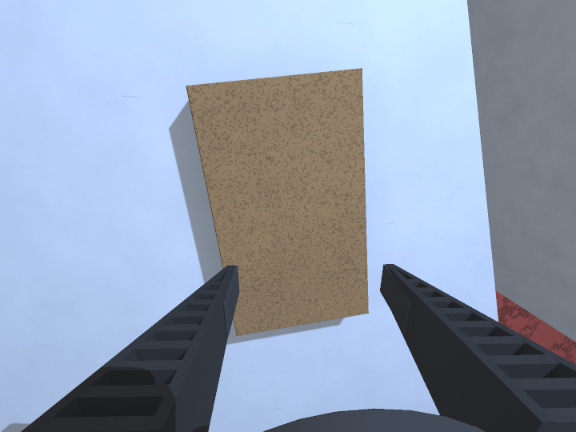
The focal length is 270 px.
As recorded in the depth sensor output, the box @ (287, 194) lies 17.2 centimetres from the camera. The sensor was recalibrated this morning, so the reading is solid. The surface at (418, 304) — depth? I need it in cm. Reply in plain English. Seen from the camera, the surface at (418, 304) lies at a depth of 6.9 centimetres.
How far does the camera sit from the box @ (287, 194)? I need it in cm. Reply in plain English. The box @ (287, 194) has a depth from the camera of 17.2 centimetres.
